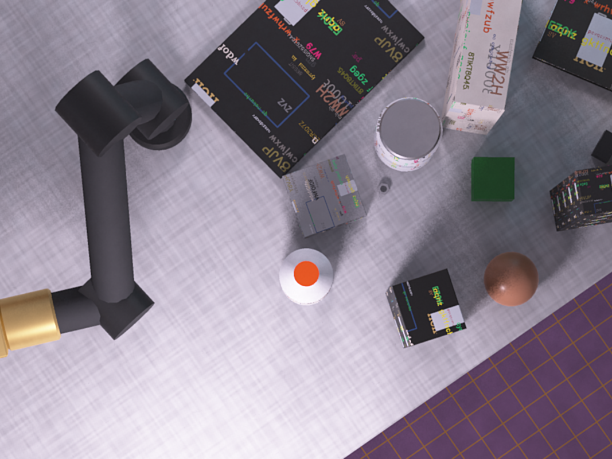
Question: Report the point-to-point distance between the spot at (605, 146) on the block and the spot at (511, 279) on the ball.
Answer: It's about 0.21 m.

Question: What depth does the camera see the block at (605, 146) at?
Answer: It's about 2.79 m away.

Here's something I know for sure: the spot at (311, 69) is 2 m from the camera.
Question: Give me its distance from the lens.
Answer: The camera is 2 m from the spot at (311, 69).

